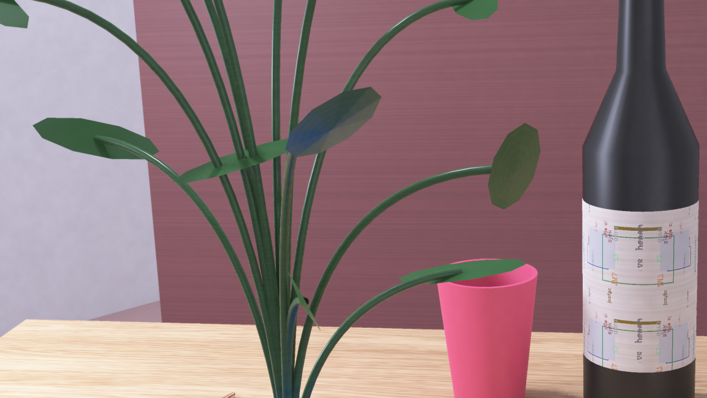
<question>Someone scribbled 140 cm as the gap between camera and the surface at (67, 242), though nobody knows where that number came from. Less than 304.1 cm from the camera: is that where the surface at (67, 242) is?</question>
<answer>No.</answer>
